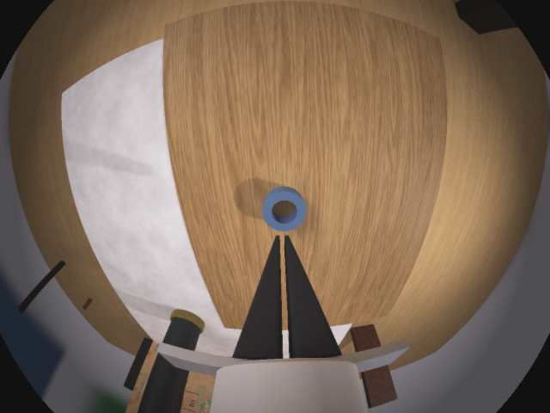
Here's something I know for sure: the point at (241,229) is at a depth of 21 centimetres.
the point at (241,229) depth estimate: 21 centimetres
